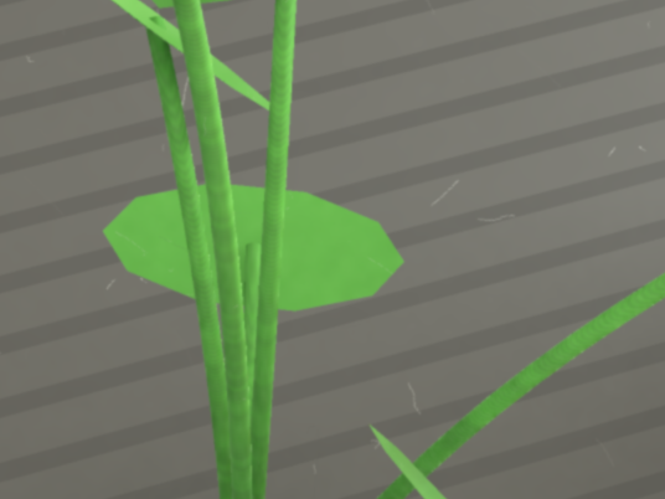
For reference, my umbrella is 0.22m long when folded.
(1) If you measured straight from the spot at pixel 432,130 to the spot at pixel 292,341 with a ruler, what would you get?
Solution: 0.086m
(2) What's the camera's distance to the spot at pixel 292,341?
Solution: 0.749m
